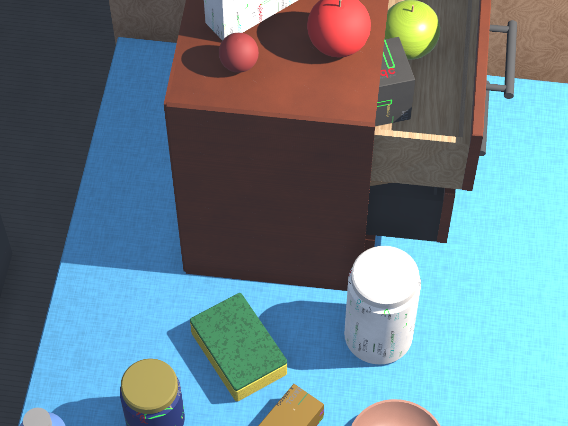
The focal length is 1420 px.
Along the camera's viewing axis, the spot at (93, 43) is 2.87 m out.
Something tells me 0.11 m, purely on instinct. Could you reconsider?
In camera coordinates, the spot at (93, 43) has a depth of 2.87 m.
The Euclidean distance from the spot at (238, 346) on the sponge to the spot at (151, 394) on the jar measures 0.15 m.
